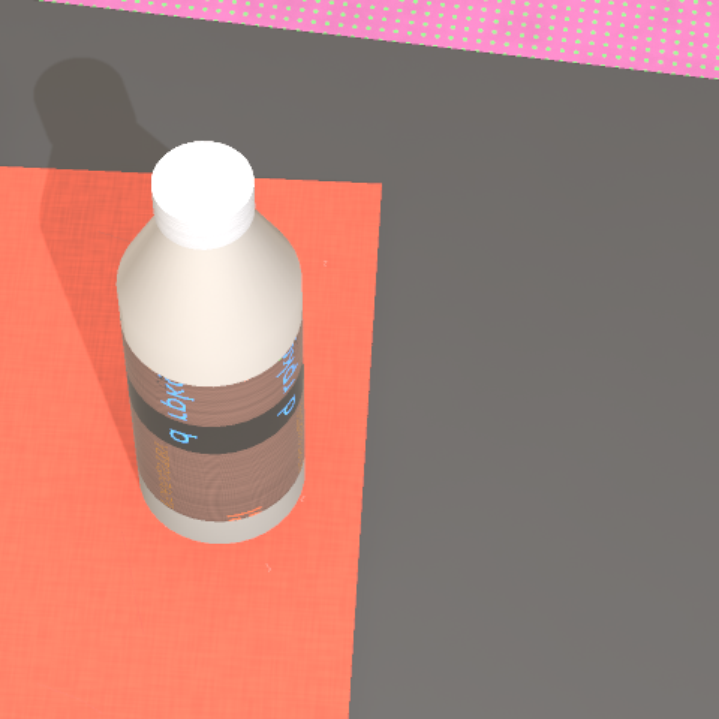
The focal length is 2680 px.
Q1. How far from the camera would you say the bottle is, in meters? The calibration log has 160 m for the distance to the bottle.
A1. That 160 m doesn't fit this picture. I'd estimate 0.802 m.

